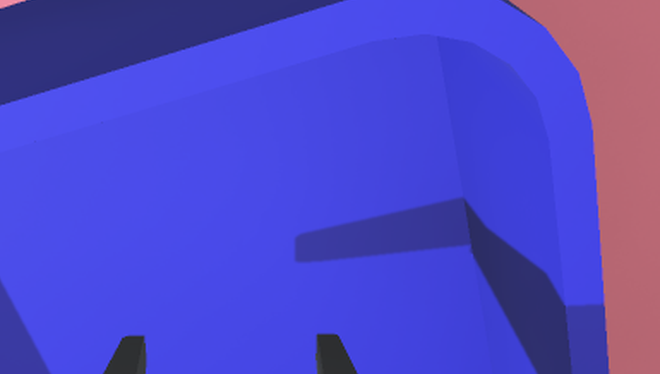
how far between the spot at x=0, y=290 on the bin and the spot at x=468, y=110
9.4 cm
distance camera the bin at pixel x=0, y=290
15.4 cm
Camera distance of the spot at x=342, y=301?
16.7 cm
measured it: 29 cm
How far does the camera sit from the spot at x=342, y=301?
29 cm
